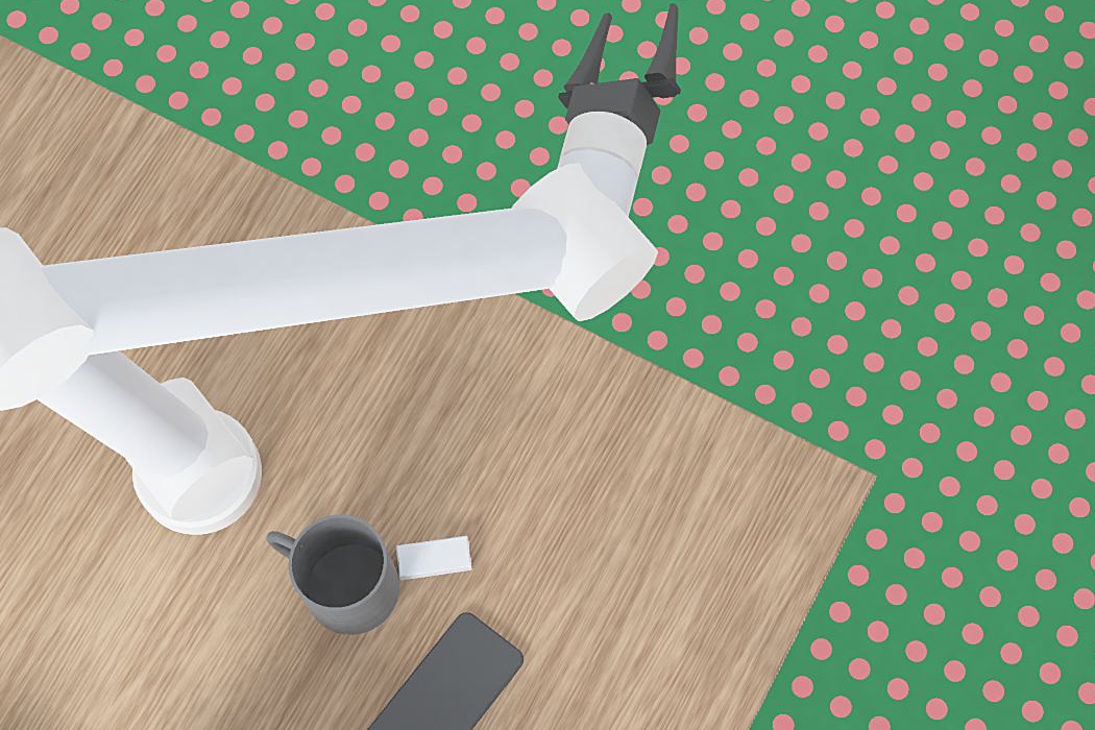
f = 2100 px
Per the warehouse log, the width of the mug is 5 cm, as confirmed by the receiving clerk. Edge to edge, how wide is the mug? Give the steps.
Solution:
Real size ≈ 5.0 cm (from the question)
No estimate is needed, so the answer is 5.0 cm.
